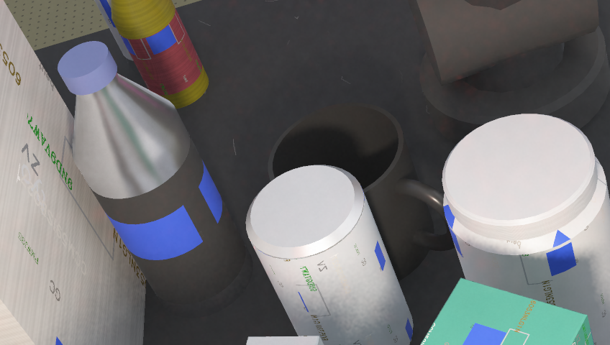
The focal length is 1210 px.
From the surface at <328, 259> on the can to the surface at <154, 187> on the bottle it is 12.6 centimeters.
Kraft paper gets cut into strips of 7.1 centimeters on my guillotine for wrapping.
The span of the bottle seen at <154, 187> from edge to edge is 6.5 centimeters.
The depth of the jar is 57.5 centimeters.
